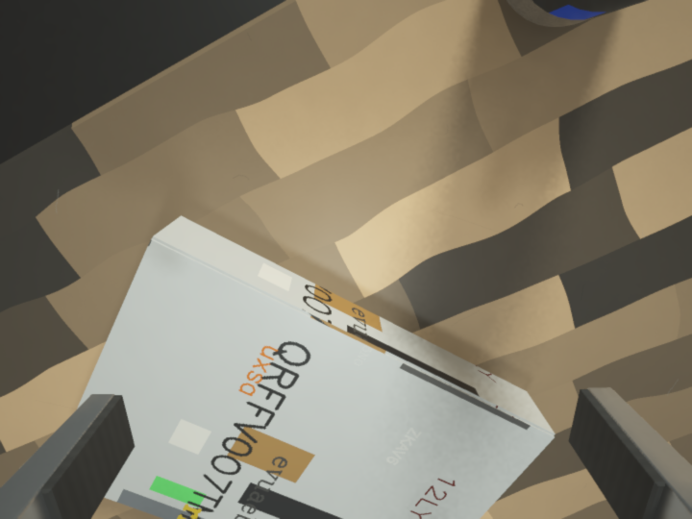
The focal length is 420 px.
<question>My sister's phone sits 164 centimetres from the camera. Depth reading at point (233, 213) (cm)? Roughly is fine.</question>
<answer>18 centimetres</answer>
